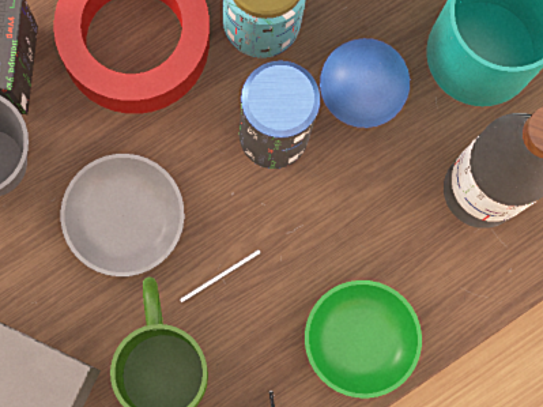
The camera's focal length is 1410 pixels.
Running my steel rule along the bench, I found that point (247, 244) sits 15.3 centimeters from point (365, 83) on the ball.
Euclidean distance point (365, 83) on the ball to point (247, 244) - 15.3 centimeters
